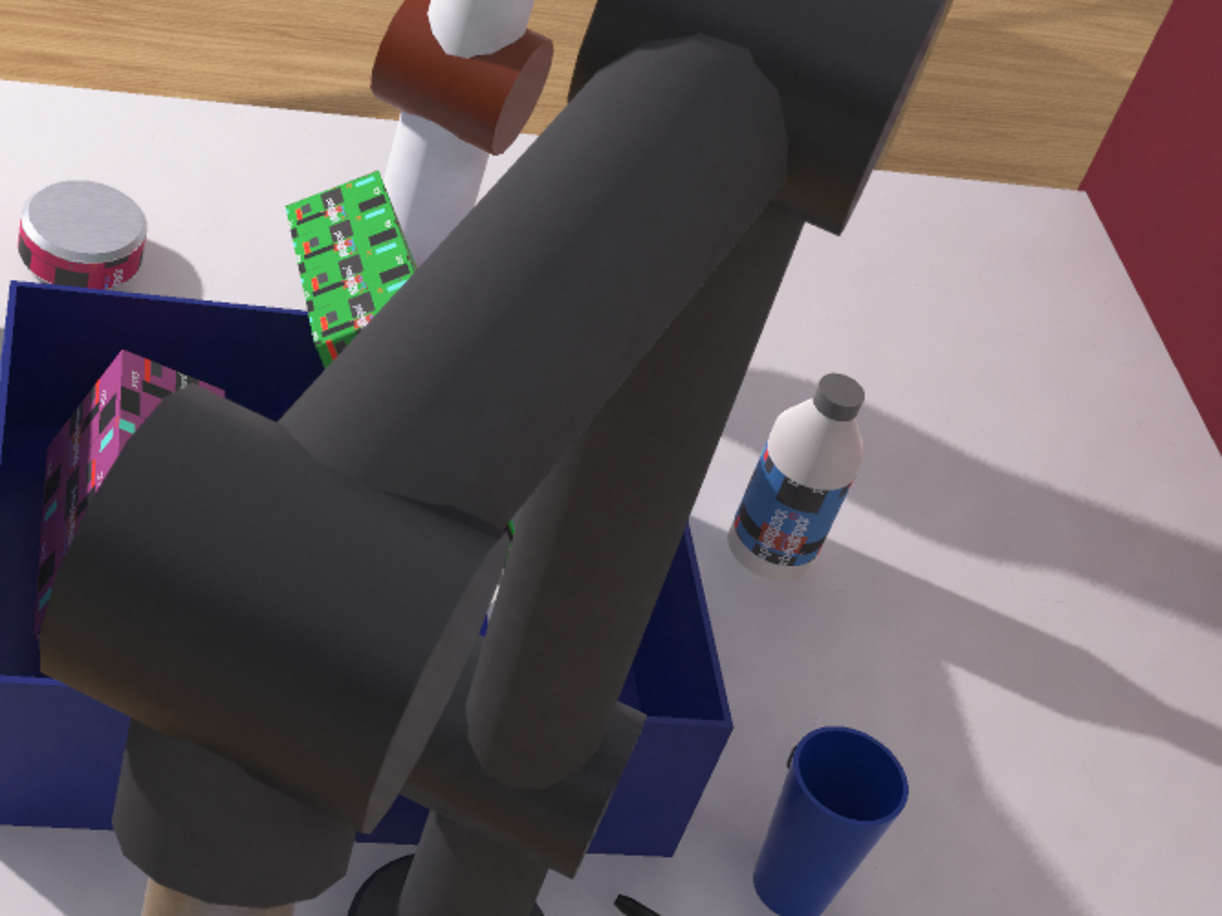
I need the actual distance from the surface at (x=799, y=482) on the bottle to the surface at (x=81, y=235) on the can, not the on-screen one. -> roughly 0.51 metres
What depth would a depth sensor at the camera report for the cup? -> roughly 1.2 metres
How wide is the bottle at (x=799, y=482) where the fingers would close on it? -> roughly 0.06 metres
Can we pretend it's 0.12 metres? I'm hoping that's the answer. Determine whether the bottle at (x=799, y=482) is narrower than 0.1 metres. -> yes
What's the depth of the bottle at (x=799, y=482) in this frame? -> roughly 1.41 metres
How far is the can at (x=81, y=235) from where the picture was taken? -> roughly 1.5 metres
